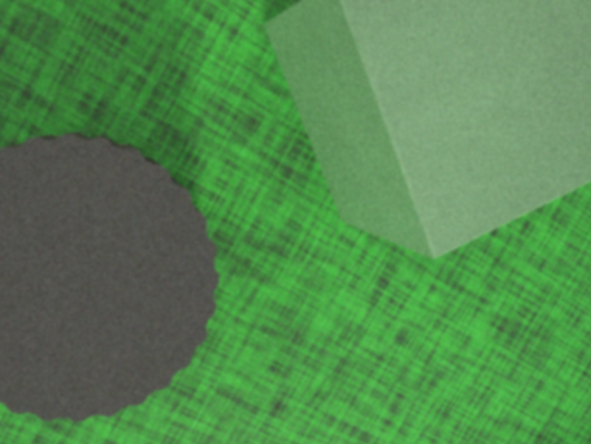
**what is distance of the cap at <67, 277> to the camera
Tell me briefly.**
Roughly 124 mm.

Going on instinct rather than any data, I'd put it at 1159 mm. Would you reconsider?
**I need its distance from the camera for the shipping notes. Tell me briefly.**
124 mm, roughly.

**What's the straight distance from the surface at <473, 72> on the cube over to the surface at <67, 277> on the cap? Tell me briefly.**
Just about 82 mm.

